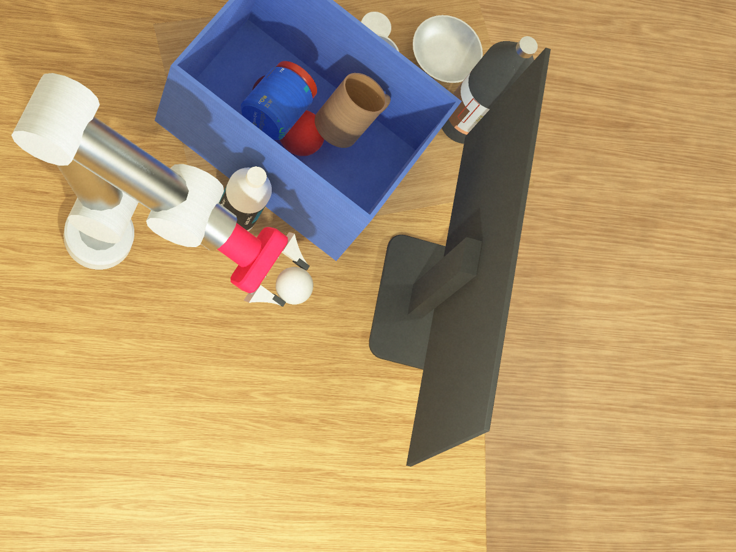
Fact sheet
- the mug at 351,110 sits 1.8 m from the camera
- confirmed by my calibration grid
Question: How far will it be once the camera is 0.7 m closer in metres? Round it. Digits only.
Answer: 1.1

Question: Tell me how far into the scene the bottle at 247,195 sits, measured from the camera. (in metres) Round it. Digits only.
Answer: 1.7

